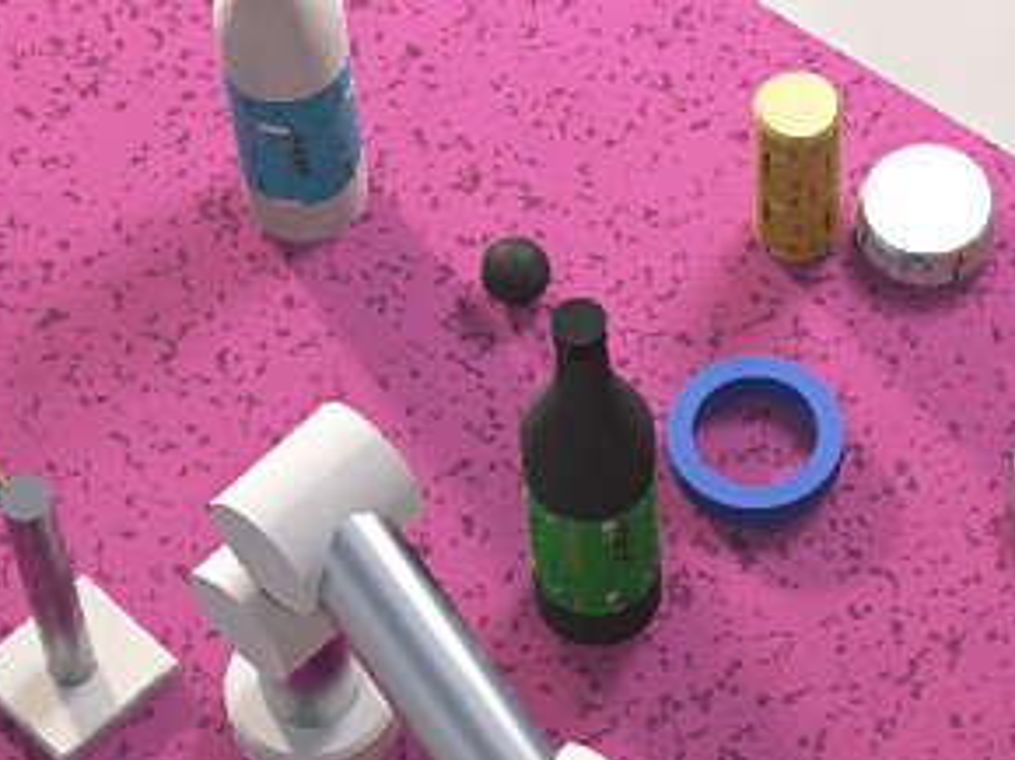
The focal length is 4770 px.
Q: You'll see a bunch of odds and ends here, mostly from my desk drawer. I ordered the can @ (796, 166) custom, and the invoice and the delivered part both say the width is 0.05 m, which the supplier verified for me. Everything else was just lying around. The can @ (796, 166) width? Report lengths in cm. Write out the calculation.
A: Actual span = 5.0 cm (your figure)
No estimate is needed, so the answer is 5.0 cm.
